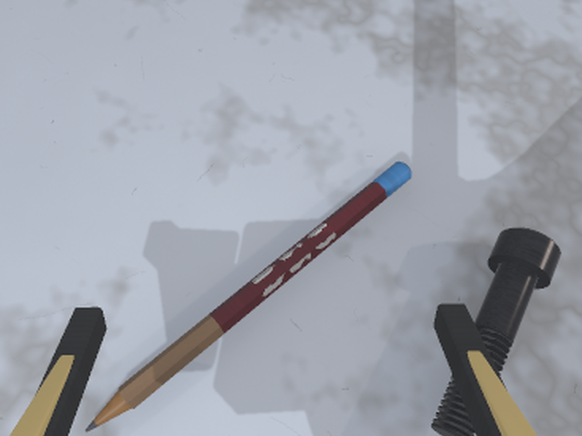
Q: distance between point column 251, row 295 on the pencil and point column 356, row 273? Roughly 3.6 centimeters
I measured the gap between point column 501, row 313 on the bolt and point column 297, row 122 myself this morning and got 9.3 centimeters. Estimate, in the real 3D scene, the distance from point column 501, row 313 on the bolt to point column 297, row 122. 9.3 centimeters
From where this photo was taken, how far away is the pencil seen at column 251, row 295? Roughly 15.7 centimeters
